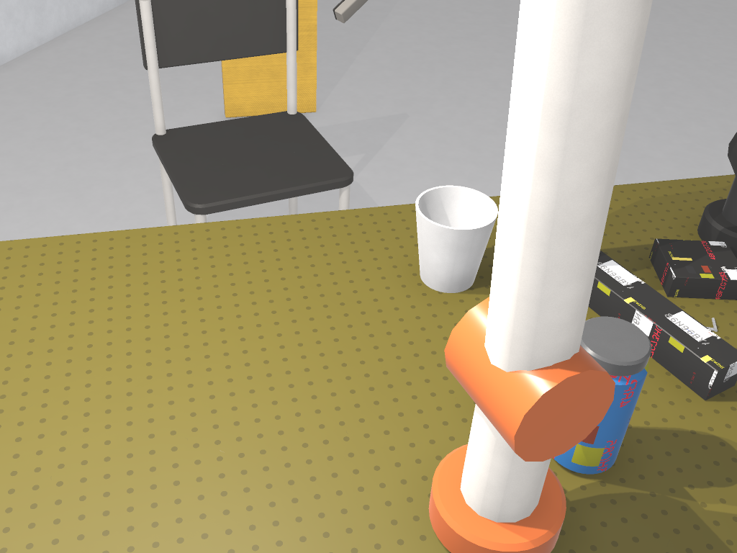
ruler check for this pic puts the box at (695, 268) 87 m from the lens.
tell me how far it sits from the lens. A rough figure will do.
About 87 cm, going by the photo. Is 87 m a typo?
